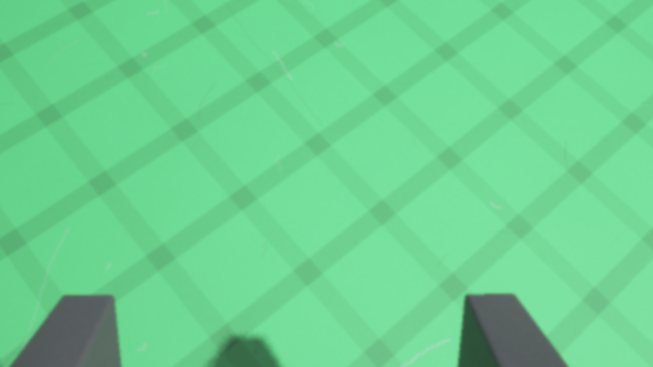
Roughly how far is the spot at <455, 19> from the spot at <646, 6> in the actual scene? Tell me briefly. Roughly 7.7 centimeters.
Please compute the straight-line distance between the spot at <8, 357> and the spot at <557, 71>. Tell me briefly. Close to 19.9 centimeters.
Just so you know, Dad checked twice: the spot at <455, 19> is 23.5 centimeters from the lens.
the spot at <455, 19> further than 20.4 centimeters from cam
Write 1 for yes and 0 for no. 1
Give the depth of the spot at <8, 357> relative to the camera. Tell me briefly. 17 centimeters.
